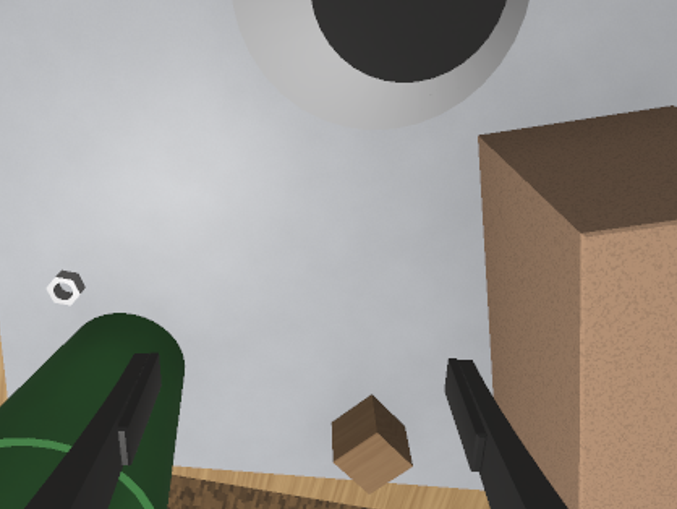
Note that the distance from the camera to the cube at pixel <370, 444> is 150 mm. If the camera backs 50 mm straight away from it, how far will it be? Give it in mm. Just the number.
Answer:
200
